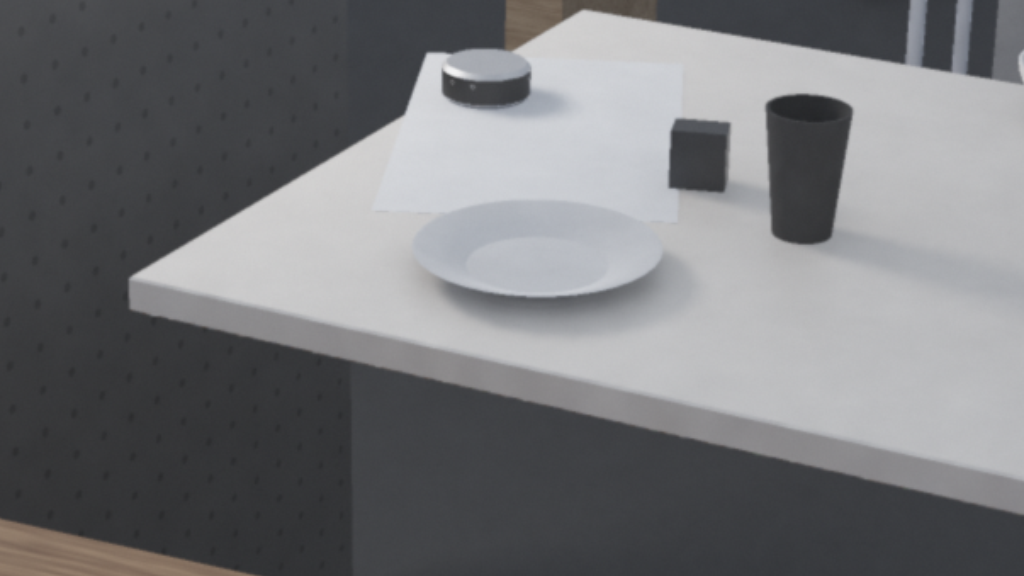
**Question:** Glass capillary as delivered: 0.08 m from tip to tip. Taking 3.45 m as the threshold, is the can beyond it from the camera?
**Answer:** No.

